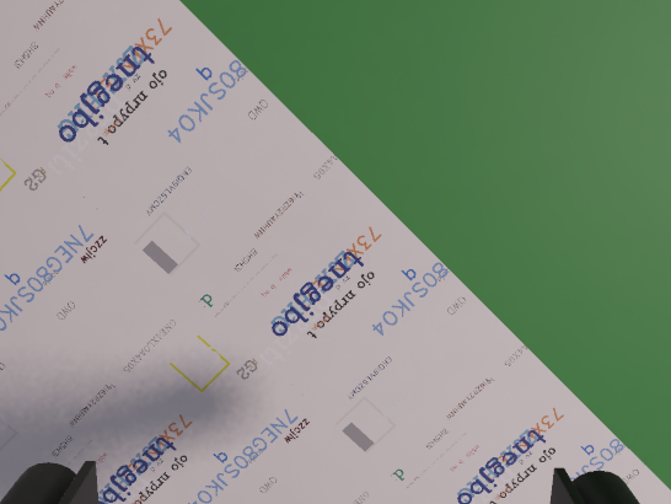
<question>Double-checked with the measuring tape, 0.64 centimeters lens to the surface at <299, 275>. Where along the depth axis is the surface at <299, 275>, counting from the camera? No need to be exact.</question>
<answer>That 0.64 centimeters doesn't fit this picture. I'd estimate 17 centimeters.</answer>
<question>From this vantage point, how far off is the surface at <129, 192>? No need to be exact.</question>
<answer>16 centimeters</answer>
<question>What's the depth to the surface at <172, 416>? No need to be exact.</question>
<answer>18 centimeters</answer>
